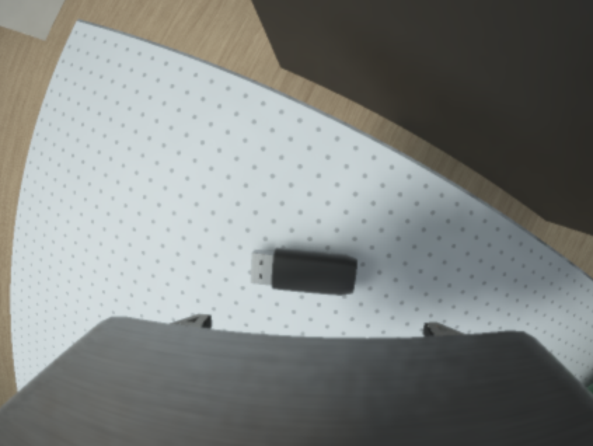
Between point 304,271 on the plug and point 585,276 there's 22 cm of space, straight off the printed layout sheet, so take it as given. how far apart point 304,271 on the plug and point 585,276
22 cm
